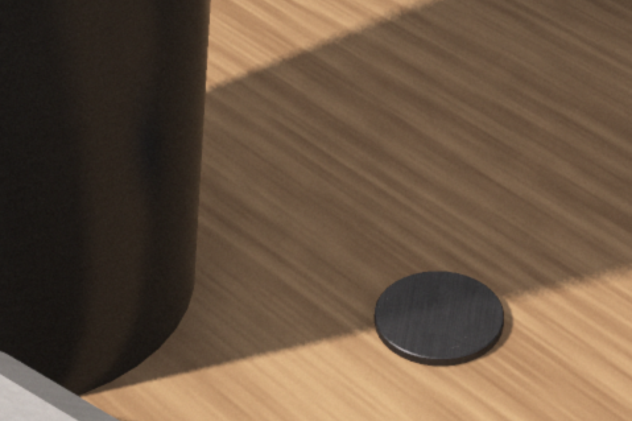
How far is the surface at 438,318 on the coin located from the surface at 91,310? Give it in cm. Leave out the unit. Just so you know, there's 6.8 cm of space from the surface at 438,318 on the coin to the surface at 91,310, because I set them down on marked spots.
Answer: 6.8
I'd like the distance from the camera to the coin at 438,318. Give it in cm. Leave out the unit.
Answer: 32
